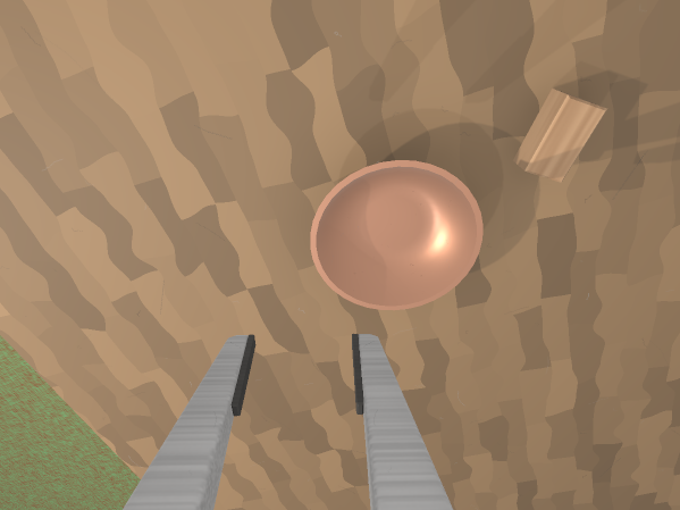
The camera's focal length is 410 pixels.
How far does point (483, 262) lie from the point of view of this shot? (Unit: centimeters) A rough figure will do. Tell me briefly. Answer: Close to 24 cm.
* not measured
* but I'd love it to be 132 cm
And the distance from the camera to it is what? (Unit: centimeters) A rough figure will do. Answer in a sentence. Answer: It's roughly 24 cm from the lens.
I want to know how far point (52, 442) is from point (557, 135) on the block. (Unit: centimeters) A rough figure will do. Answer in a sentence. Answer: They're about 173 cm apart.
